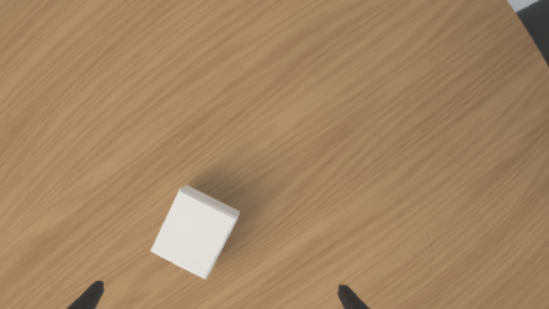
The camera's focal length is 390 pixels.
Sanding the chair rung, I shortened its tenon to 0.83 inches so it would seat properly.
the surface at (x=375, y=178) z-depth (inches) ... 7.7
